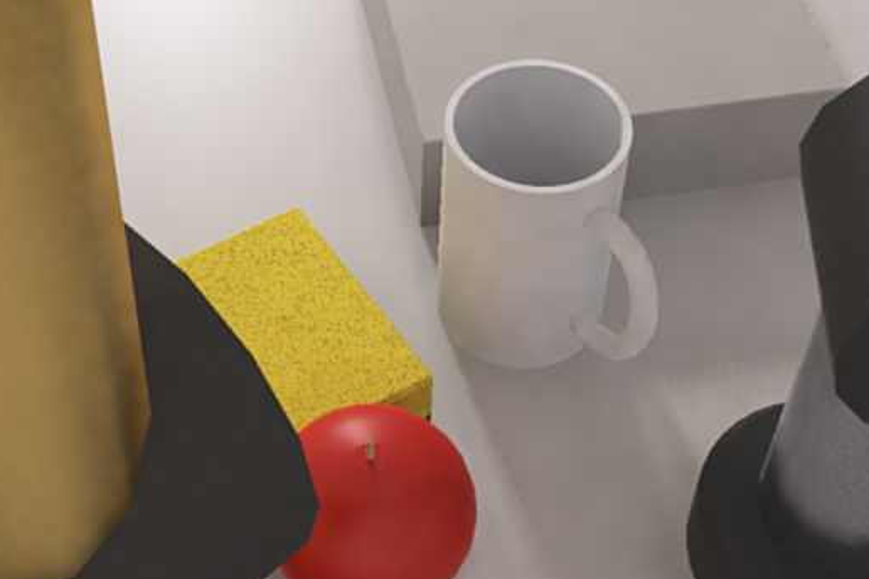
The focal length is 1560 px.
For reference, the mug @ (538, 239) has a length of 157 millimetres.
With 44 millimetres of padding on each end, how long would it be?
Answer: 245 millimetres.
